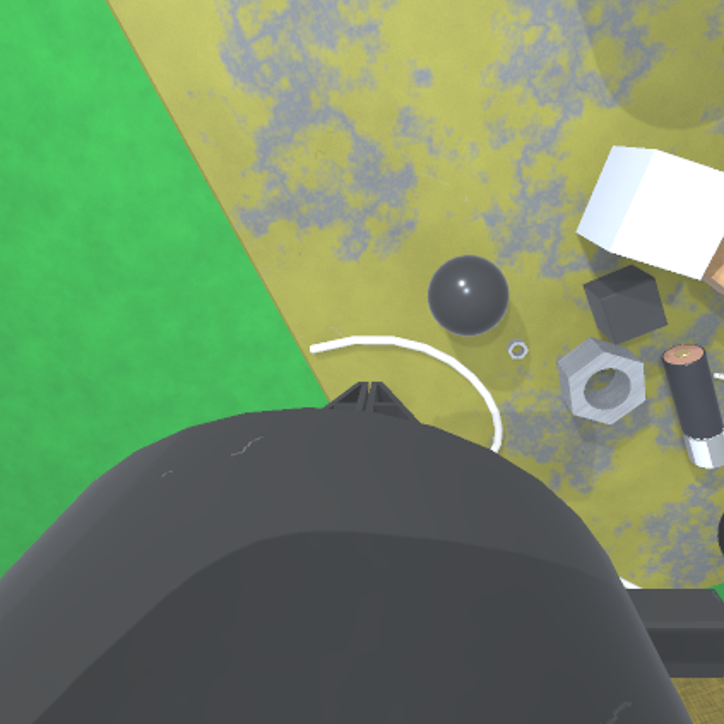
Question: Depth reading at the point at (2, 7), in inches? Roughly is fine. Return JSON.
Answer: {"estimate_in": 32}

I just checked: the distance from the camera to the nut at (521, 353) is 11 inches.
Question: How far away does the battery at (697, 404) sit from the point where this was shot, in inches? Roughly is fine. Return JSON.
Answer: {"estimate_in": 11}

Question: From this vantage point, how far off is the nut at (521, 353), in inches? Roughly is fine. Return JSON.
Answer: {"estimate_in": 11}

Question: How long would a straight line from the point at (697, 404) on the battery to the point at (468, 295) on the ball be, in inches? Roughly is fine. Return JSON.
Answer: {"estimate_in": 6}

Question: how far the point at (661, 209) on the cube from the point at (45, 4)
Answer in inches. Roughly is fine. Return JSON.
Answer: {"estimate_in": 39}

